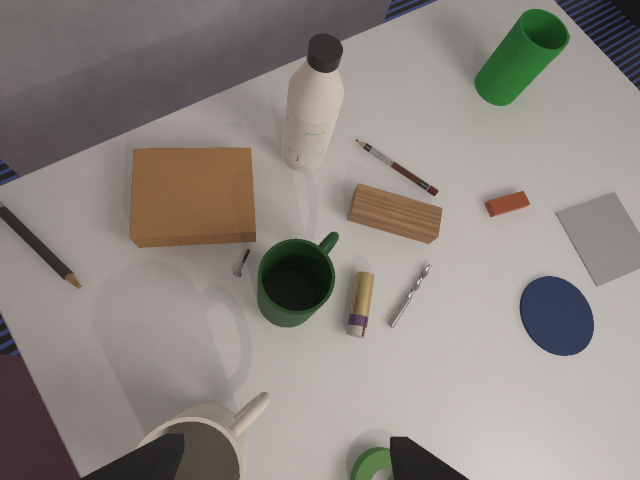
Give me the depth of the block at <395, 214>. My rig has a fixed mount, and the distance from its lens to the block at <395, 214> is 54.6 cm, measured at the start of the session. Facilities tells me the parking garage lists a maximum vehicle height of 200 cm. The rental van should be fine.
54.6 cm
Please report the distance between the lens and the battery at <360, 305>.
50.6 cm
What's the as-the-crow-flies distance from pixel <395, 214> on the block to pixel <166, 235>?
30.5 cm
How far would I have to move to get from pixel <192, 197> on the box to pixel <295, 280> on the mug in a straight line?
17.3 cm
